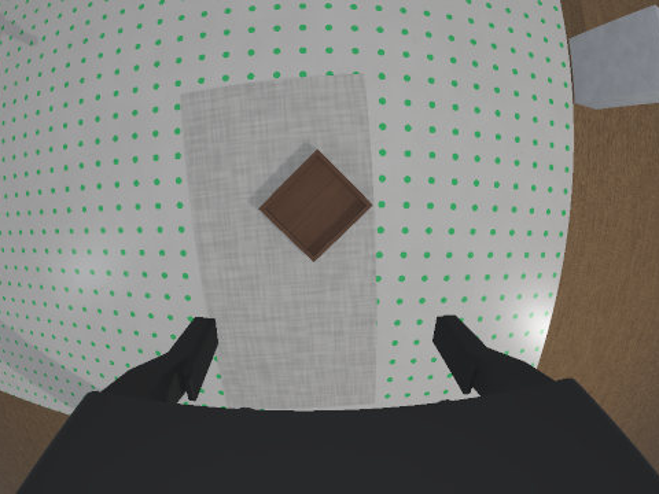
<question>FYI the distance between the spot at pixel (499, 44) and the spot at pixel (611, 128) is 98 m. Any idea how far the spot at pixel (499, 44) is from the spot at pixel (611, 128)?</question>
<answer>That 98 m doesn't fit this picture. I'd estimate 1.46 m.</answer>
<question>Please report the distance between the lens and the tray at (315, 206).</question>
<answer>About 0.377 m</answer>
